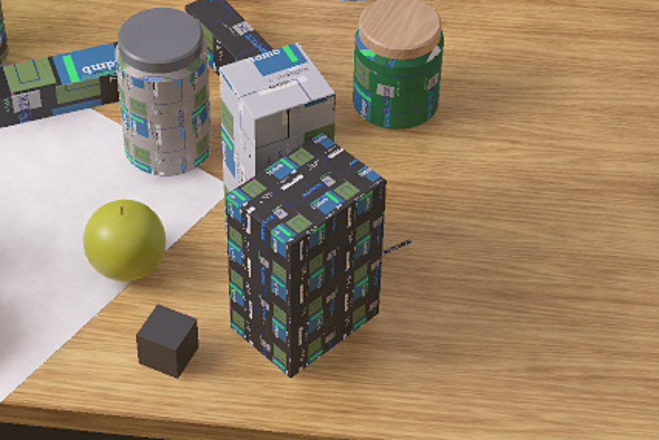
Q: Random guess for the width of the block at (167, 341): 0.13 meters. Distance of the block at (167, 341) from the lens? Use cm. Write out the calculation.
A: Physical size ≈ 4.8 cm
Edge pixels: (139, 330), (194, 351)
Size in the image = √((194 − 139)² + (351 − 330)²) = 59 px
Focal length ≈ 1700 px
Distance = focal length × physical size ÷ size in the image = 1700 × 4.8 ÷ 59 = 138.3 cm
